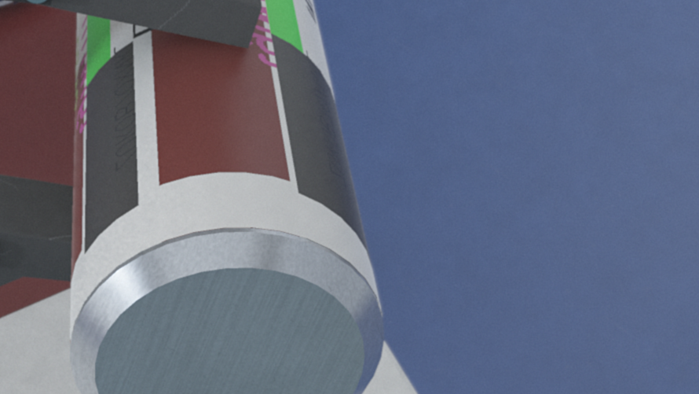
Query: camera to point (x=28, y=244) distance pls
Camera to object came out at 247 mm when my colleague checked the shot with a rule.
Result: 247 mm from the camera.
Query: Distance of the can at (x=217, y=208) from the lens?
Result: Depth: 196 mm.
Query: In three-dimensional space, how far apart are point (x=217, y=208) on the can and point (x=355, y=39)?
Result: I get 1120 mm.
